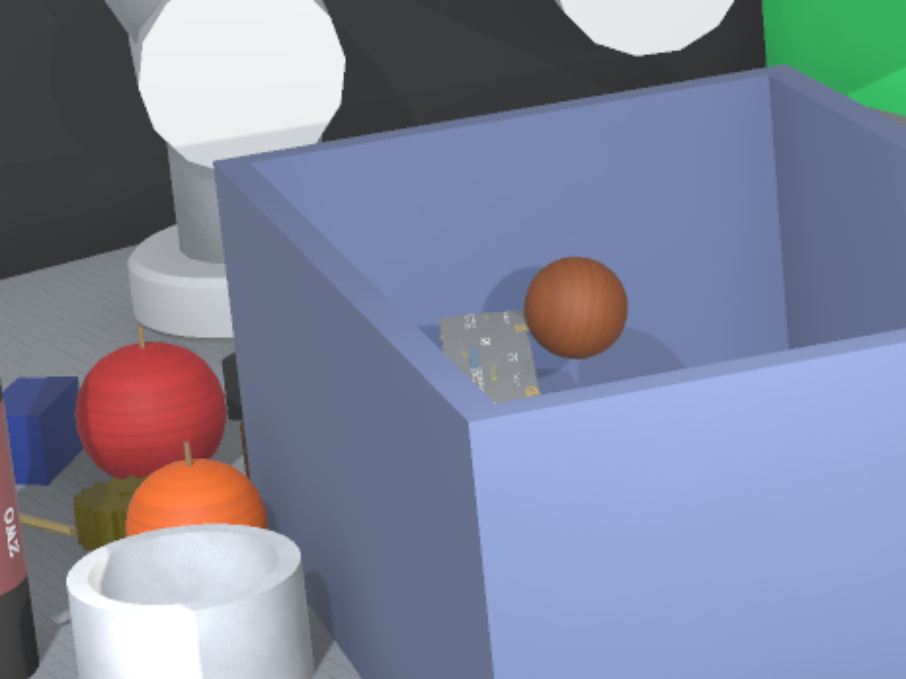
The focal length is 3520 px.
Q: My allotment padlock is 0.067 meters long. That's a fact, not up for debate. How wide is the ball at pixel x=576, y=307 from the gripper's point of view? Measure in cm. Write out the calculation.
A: Distance from the camera ≈ 144.8 cm
Edge pixels: (526, 307), (627, 307)
Apparent size = 627 - 526 = 101 px
True size = distance from the camera × apparent size / focal length = 144.8 × 101 / 3520 = 4.2 cm
